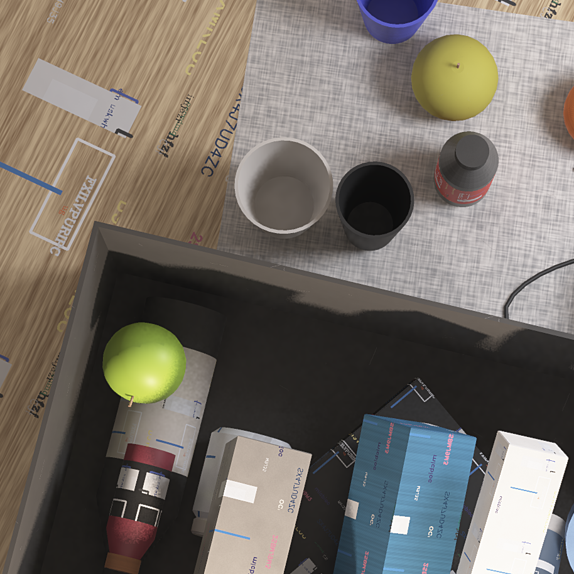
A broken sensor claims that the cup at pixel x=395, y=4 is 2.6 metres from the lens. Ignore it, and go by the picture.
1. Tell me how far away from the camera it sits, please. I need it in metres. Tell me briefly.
Seen from the camera, the cup at pixel x=395, y=4 lies at a depth of 2.05 metres.
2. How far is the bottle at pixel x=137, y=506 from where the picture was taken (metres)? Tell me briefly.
The bottle at pixel x=137, y=506 sits 1.85 metres from the camera.
